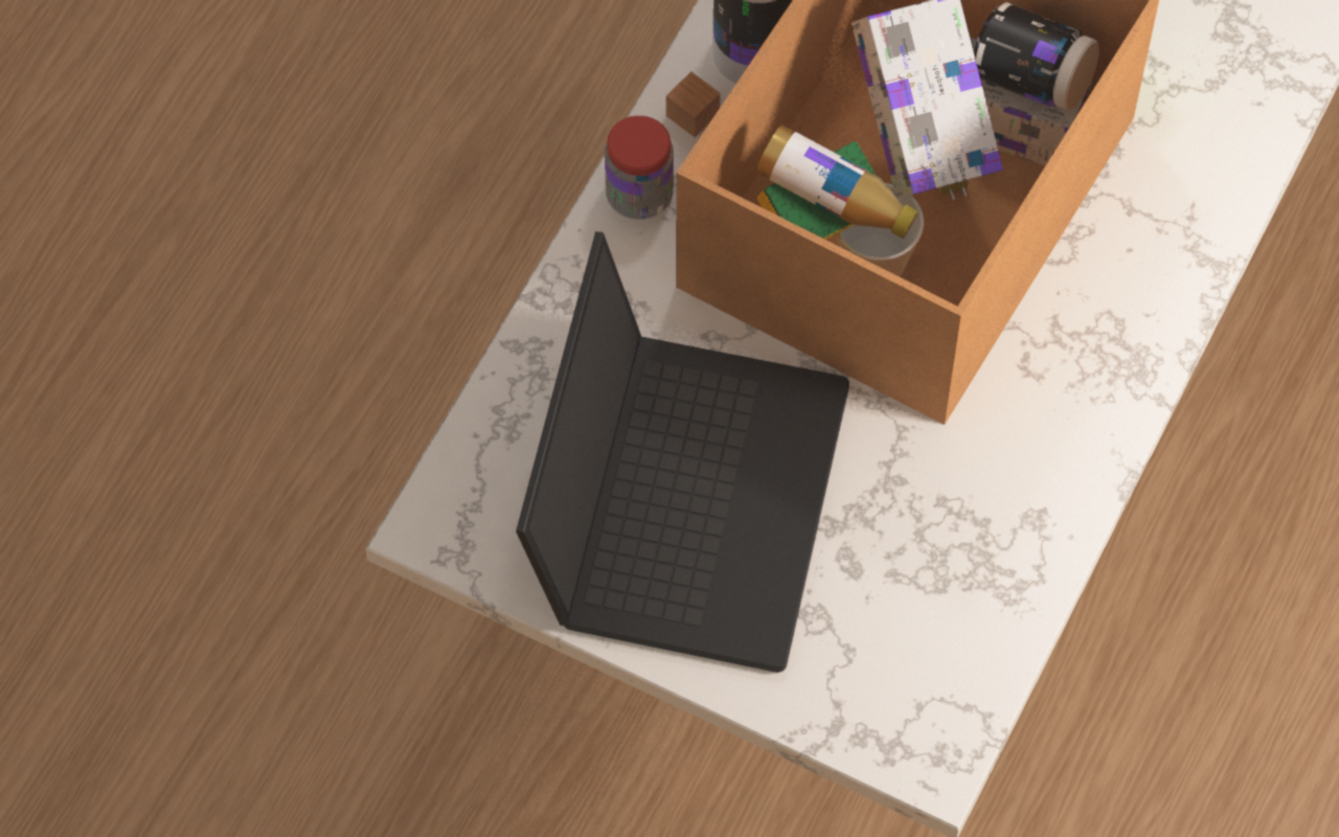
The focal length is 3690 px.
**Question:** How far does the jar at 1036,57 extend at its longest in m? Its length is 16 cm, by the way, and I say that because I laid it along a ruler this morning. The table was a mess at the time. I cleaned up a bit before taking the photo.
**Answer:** 0.16

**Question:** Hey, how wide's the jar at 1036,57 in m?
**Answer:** 0.11

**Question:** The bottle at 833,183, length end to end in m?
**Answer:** 0.21

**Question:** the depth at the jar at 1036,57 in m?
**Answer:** 4.79

